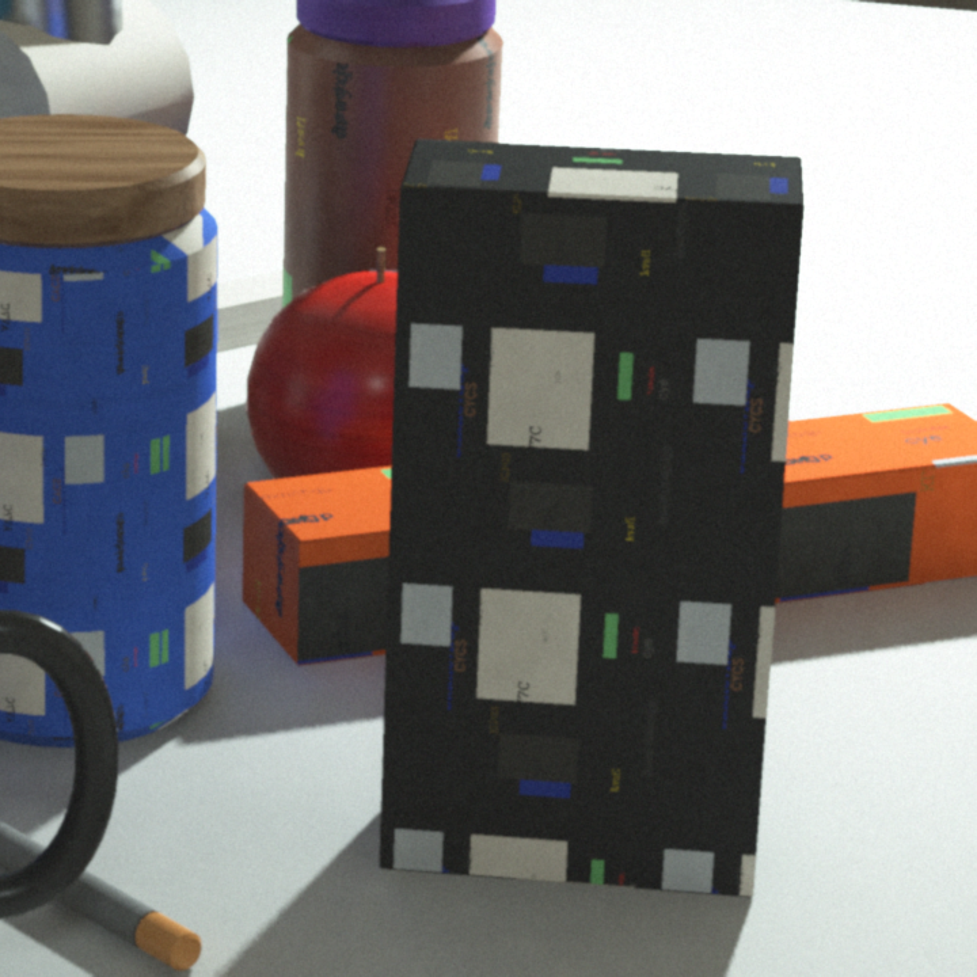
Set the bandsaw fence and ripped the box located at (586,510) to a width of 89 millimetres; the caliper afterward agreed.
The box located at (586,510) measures 89 millimetres across.
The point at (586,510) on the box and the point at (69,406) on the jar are 138 millimetres apart.
